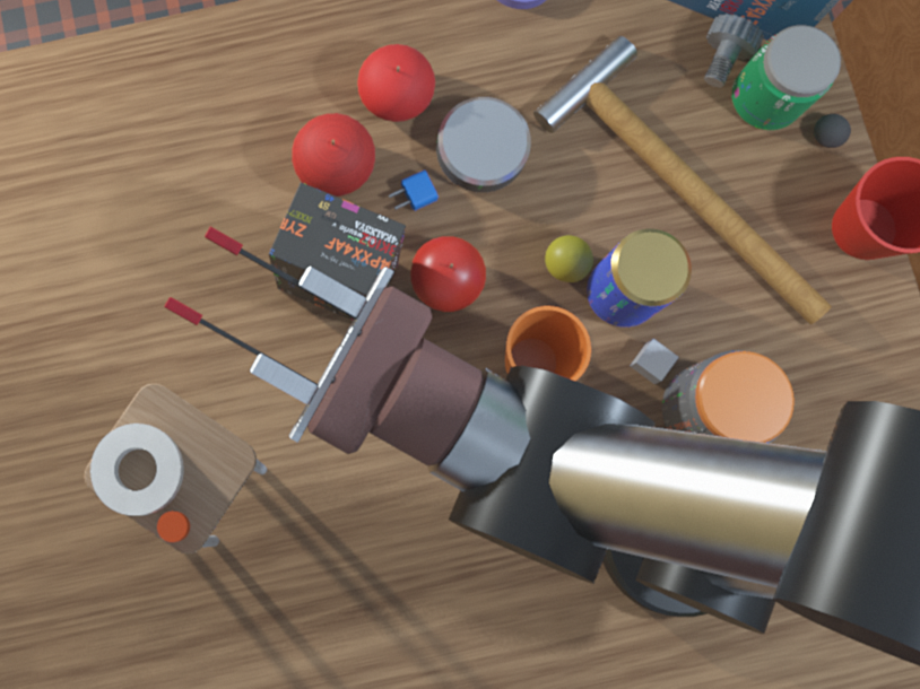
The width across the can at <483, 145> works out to 8.3 centimetres.
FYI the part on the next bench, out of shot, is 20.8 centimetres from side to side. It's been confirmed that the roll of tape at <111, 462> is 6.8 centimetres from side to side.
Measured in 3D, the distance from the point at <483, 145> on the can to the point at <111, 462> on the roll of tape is 46.7 centimetres.
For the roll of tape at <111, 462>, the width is 6.8 centimetres.
